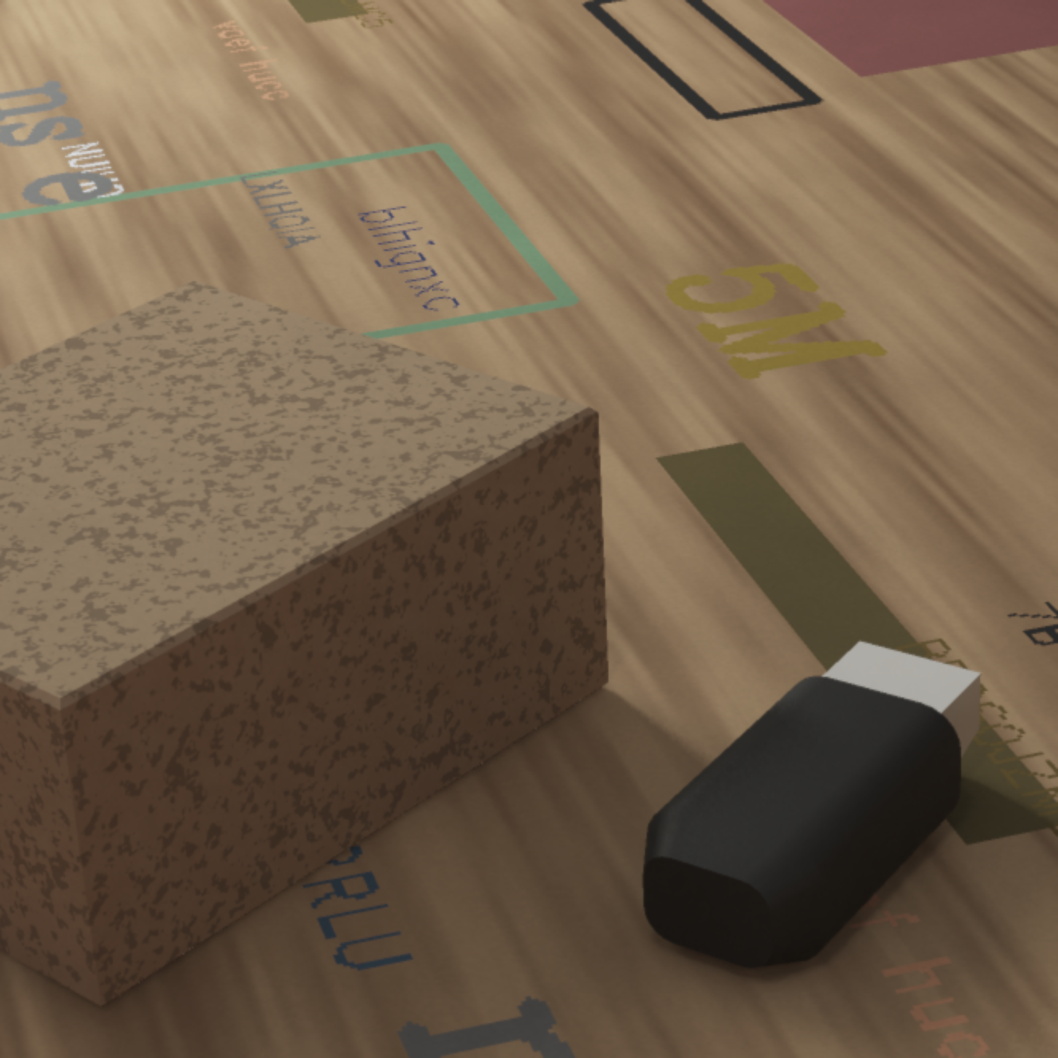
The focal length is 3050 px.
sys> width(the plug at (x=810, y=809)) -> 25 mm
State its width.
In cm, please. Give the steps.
True size = 2.5 cm (from the question)
There's nothing to calculate: the width is 2.5 cm.
